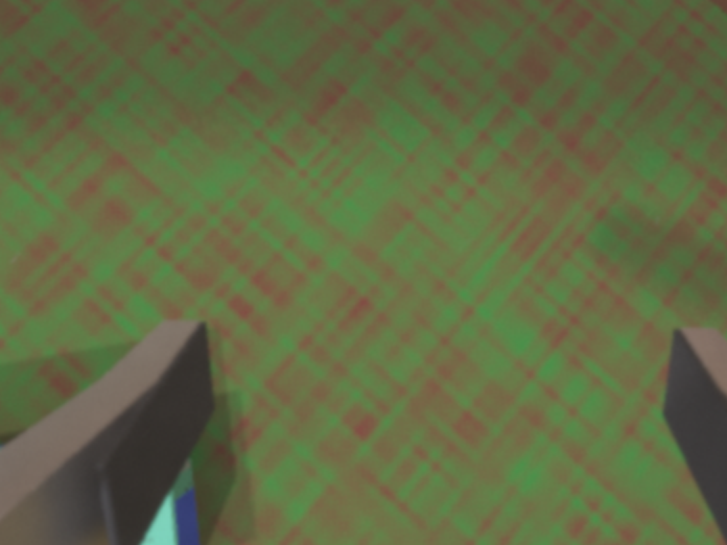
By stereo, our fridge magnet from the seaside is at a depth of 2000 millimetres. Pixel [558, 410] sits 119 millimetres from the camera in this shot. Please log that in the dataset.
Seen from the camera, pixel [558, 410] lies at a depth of 119 millimetres.
